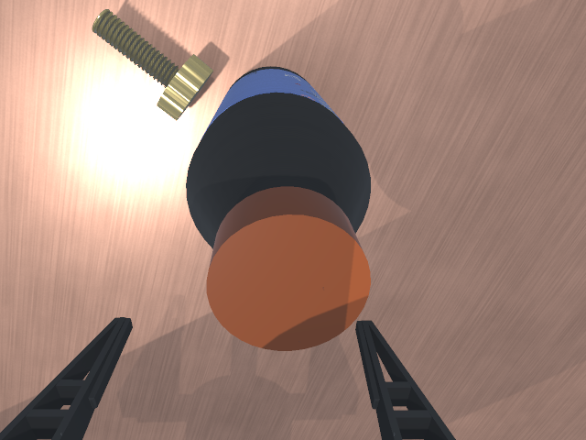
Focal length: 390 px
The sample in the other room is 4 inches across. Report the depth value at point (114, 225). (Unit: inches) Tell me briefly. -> Roughly 9 inches.
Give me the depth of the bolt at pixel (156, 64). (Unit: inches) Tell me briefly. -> About 7 inches.
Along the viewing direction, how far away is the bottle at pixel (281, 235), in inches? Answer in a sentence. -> It's about 3 inches away.
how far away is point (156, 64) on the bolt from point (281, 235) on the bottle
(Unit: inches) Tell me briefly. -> ~5 inches
